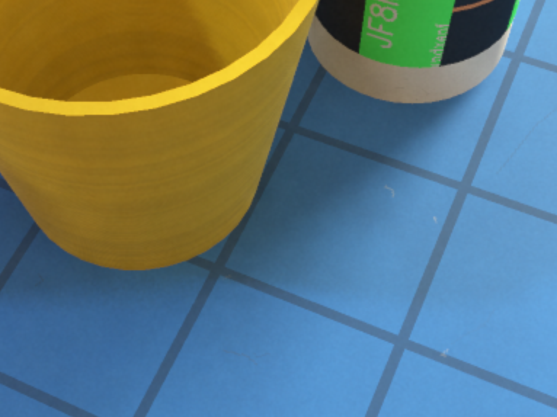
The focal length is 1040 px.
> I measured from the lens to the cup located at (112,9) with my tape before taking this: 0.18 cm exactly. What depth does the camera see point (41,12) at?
25.8 cm
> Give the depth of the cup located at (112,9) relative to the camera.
It looks closer to 26.9 cm, so I'd double-check that 0.18 cm.
